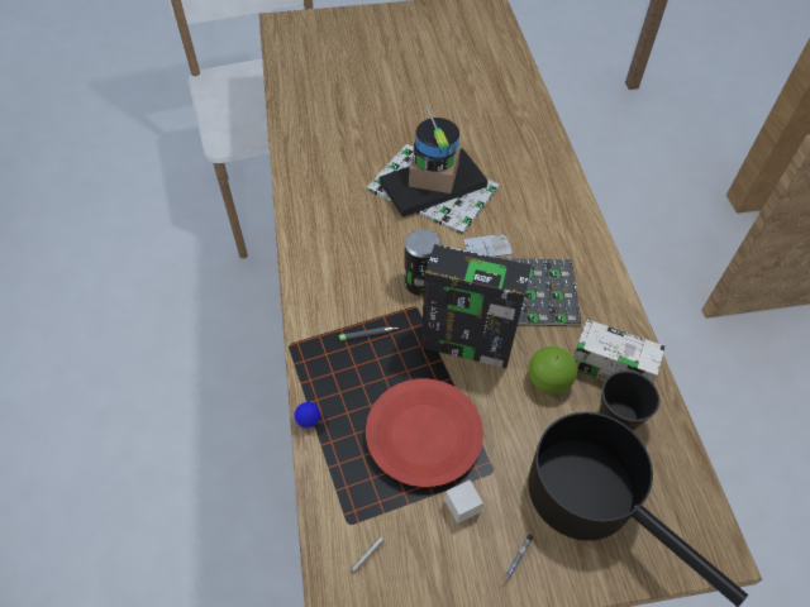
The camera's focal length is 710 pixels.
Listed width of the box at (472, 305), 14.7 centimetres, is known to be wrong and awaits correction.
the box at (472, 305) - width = 15.3 centimetres.
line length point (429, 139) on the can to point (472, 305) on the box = 40.1 centimetres.
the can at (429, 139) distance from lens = 136.2 centimetres.
